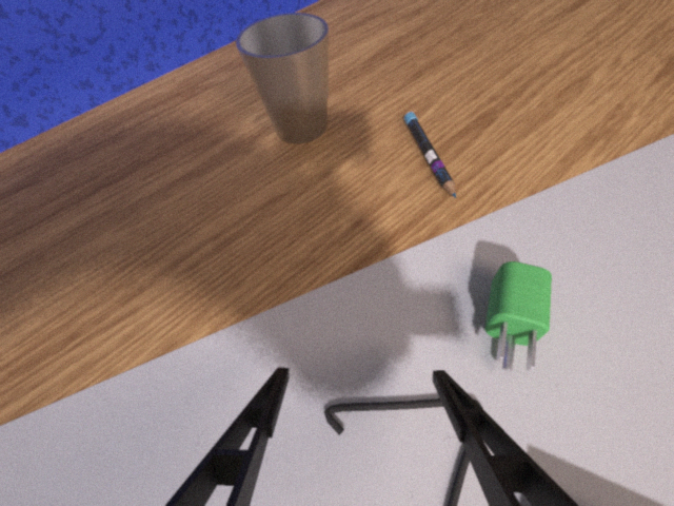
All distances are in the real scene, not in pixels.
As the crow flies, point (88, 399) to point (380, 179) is 22.5 cm.
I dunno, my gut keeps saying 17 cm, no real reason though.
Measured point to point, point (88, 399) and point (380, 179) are 22.5 cm apart.
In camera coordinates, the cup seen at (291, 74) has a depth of 23 cm.
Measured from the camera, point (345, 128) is 29.2 cm away.
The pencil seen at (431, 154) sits 25 cm from the camera.
